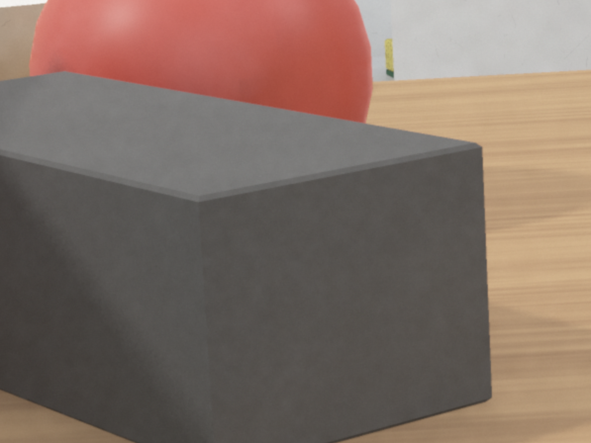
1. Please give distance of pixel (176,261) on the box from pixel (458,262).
54 millimeters
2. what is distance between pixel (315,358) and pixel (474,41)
1949 millimeters
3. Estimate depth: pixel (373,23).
2675 millimeters
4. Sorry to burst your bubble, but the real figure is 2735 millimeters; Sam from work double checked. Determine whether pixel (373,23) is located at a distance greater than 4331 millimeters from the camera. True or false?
false
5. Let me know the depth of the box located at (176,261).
401 millimeters
